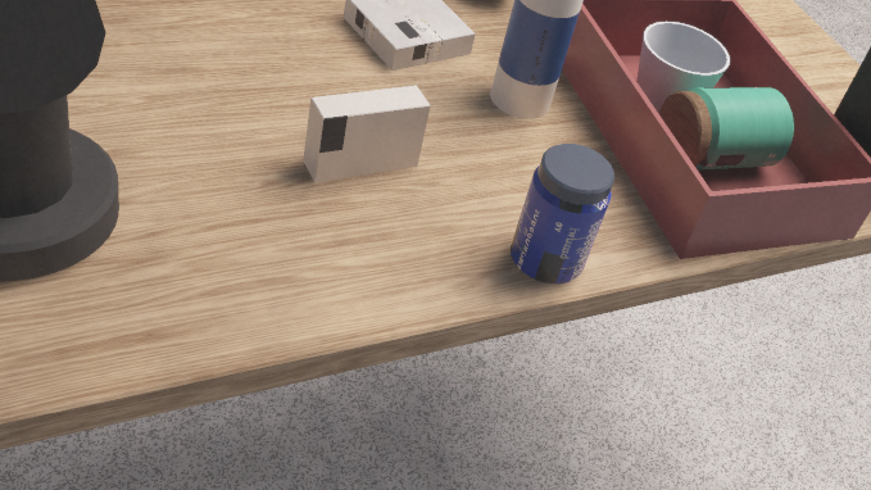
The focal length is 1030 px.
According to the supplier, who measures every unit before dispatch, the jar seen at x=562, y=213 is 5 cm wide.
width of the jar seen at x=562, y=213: 5 cm.
